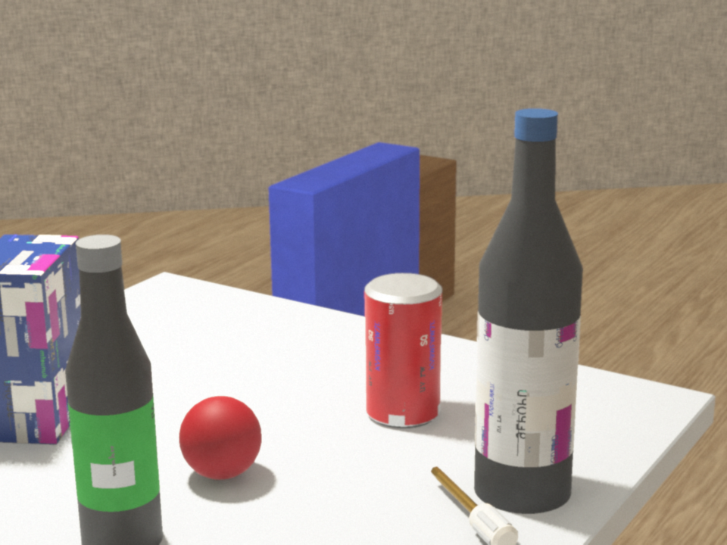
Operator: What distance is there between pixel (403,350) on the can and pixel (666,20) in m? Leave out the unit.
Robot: 3.75
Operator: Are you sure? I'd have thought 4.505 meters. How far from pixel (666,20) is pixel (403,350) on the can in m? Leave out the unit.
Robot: 3.75
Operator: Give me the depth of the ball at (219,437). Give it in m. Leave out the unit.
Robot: 0.998
